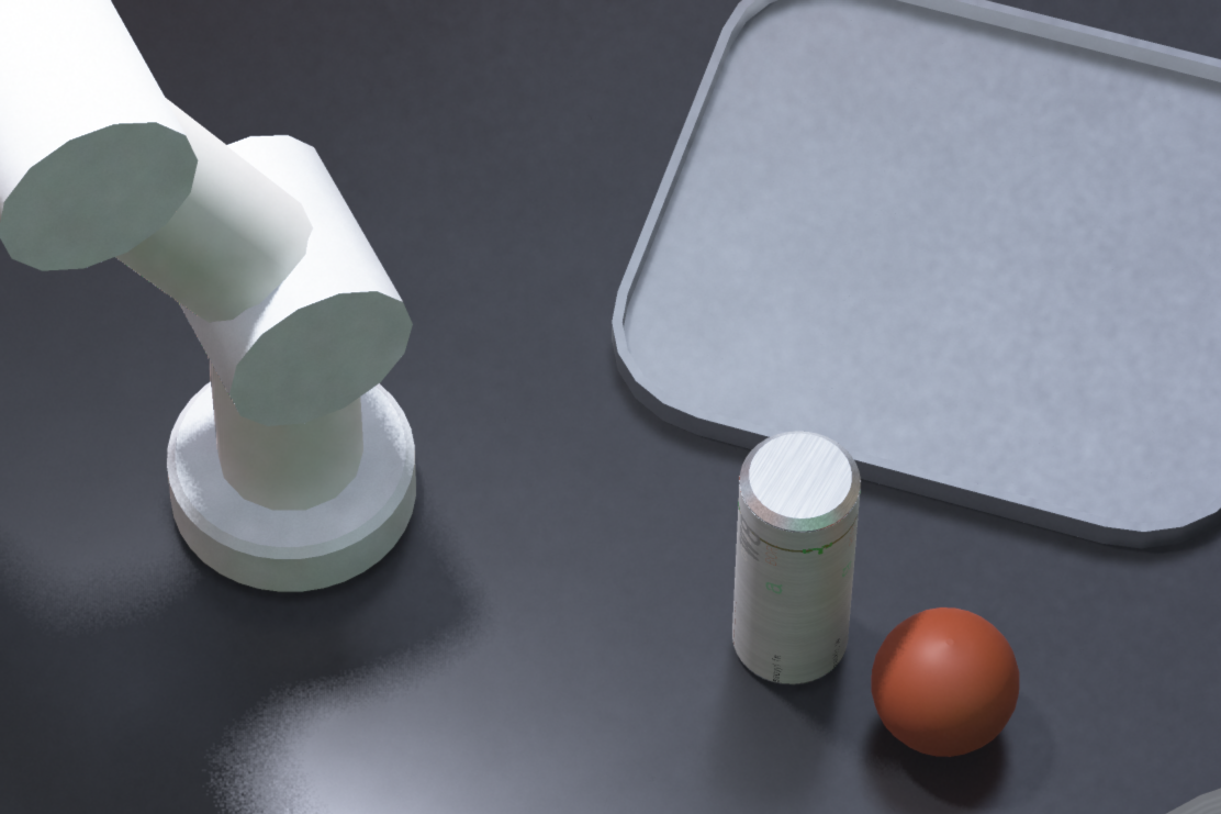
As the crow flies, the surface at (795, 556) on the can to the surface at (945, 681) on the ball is 0.1 m.
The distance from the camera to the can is 2.3 m.
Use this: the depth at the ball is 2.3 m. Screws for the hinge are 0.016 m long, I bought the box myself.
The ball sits 2.3 m from the camera.
